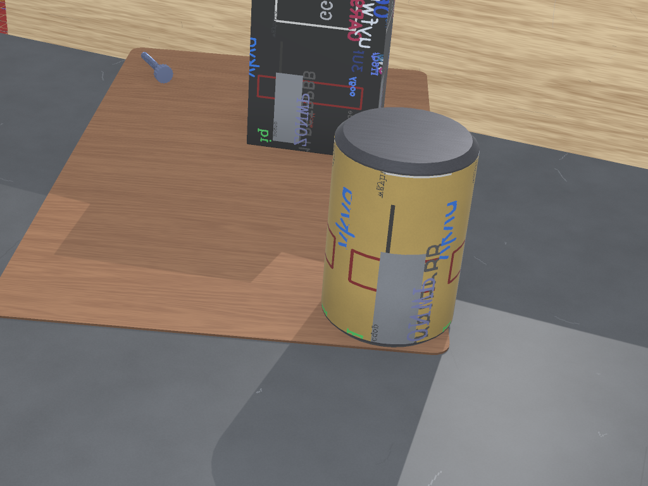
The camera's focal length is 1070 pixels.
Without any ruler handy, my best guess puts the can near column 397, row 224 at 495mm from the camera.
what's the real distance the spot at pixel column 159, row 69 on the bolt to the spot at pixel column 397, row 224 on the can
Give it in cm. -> I'd say 38.1cm.
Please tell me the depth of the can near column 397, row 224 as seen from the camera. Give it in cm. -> Around 52.8cm.
